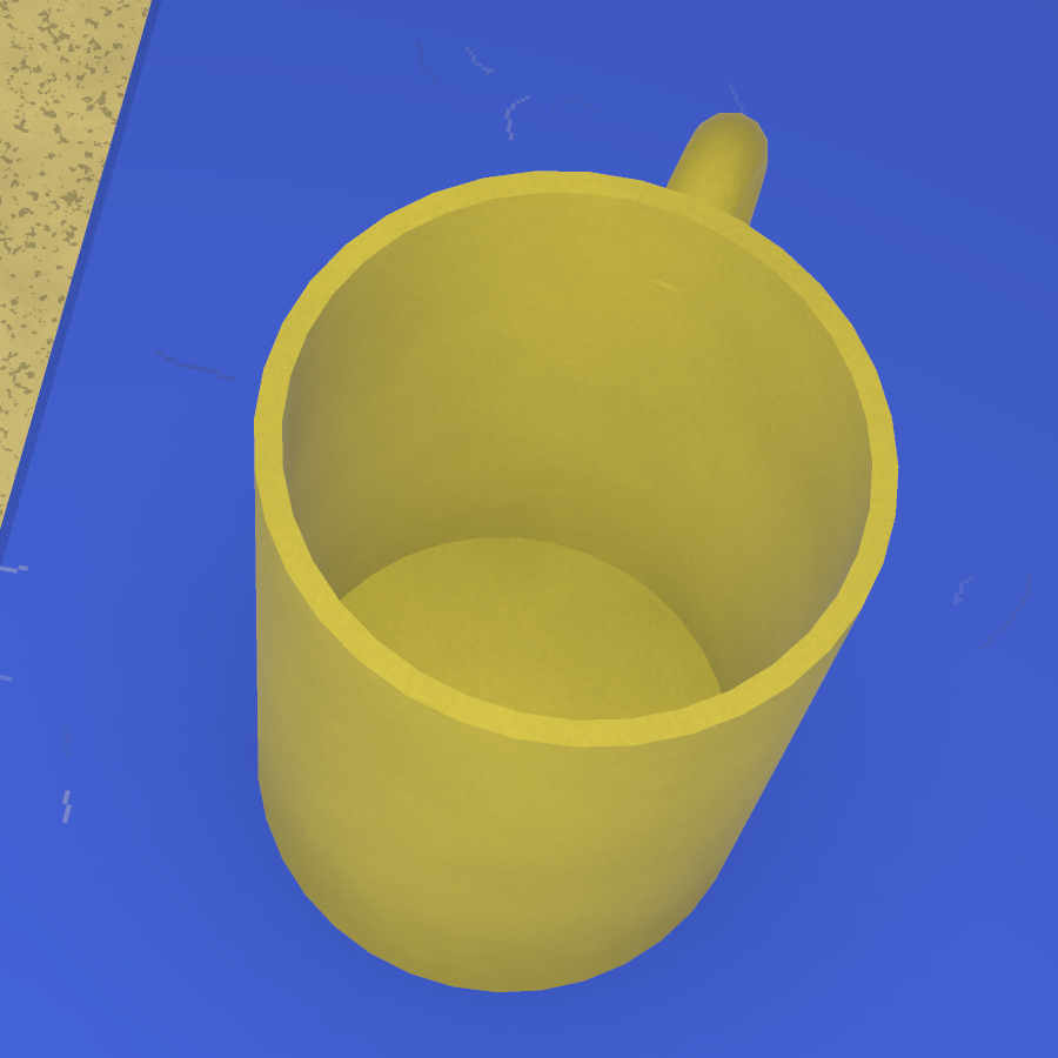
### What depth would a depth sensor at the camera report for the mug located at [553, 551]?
36.7 centimeters.

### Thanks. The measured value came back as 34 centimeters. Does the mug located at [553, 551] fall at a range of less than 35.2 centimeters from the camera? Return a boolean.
True

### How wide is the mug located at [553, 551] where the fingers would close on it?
6.4 centimeters.

